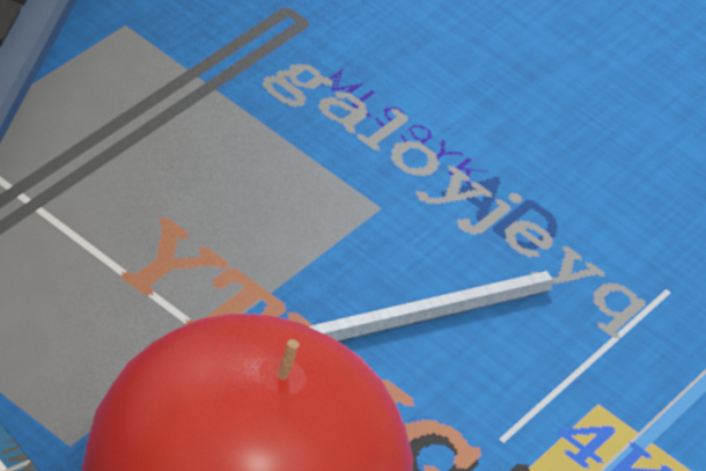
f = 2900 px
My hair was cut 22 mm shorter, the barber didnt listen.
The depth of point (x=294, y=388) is 624 mm.
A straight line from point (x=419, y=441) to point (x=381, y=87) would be 131 mm long.
